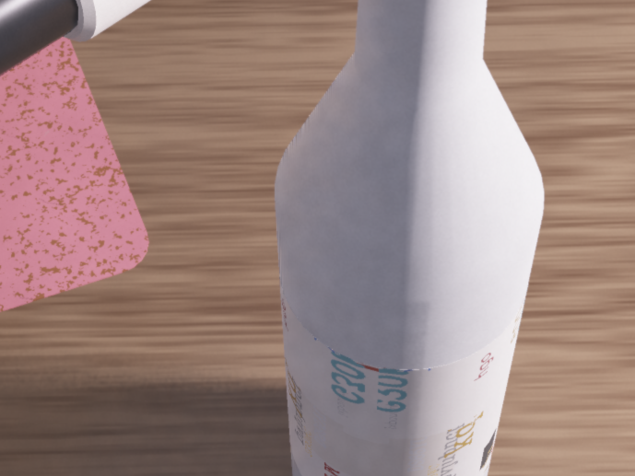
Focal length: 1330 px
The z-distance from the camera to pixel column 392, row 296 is 35.4 centimetres.
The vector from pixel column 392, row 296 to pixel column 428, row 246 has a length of 1.8 centimetres.
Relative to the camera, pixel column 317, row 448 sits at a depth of 44.9 centimetres.
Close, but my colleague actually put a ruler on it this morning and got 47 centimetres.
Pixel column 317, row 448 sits 47 centimetres from the camera.
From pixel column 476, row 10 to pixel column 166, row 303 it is 31.3 centimetres.
